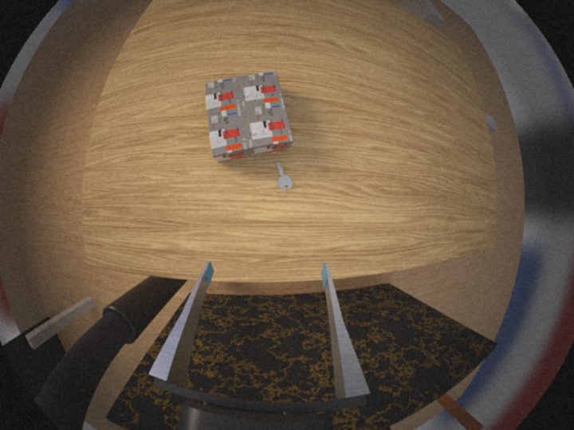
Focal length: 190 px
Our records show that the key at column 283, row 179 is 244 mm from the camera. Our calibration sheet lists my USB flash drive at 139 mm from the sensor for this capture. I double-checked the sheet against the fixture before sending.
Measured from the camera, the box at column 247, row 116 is 201 mm away.
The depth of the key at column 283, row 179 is 244 mm.
